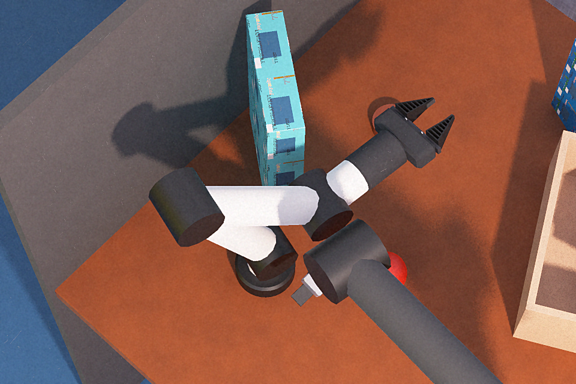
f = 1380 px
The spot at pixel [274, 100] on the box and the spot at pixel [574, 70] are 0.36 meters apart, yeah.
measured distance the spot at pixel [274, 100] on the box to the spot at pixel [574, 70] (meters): 0.36
